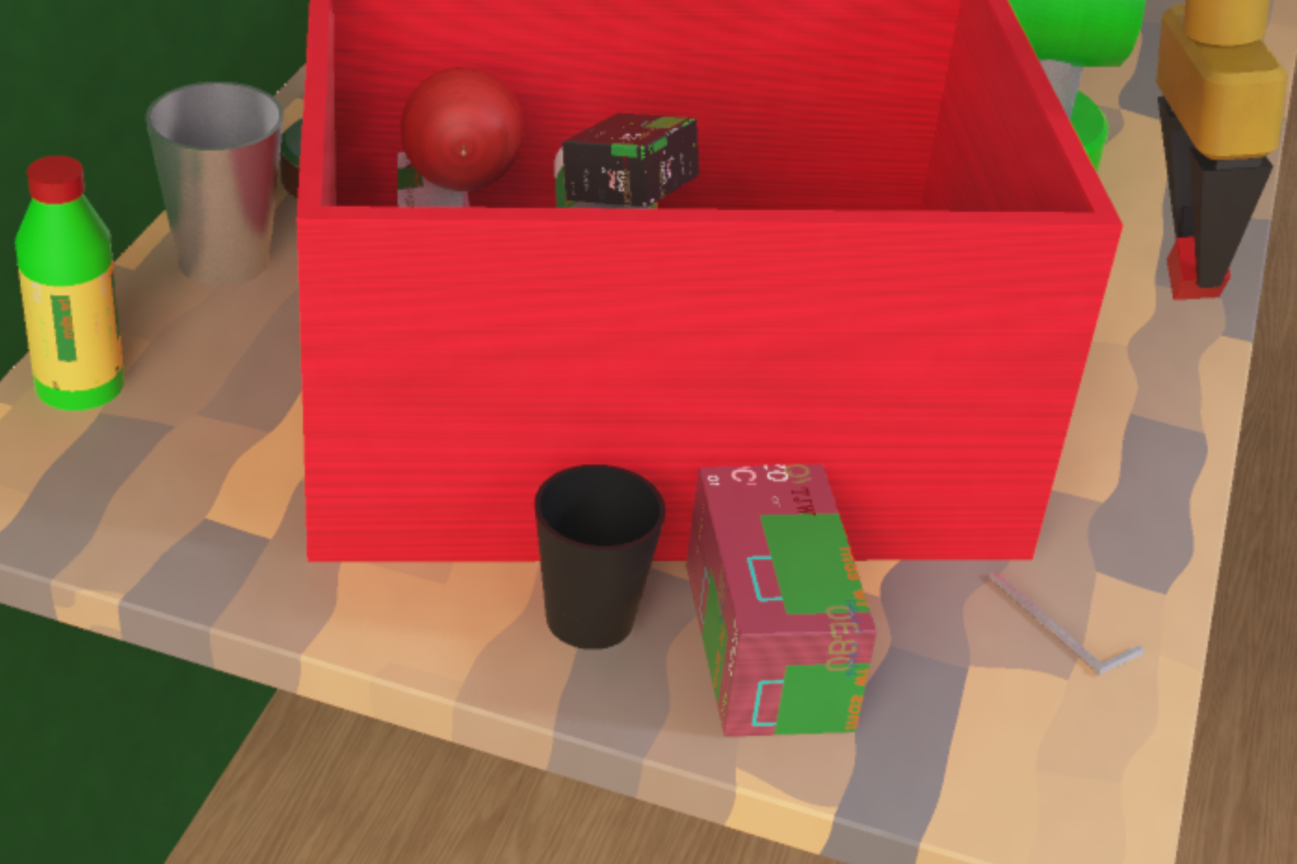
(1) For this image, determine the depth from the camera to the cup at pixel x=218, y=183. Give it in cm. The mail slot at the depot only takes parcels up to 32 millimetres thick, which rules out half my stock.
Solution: around 124.5 cm
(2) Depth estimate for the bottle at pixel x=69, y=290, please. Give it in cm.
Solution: around 114.6 cm
